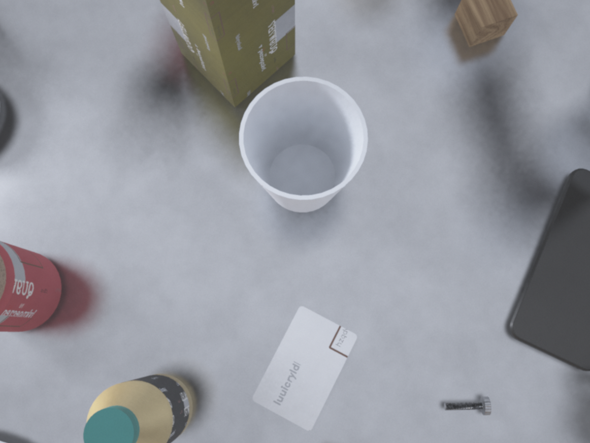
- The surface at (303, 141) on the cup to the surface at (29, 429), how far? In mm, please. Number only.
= 324
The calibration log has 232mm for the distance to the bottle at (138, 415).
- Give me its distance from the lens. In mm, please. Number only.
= 232
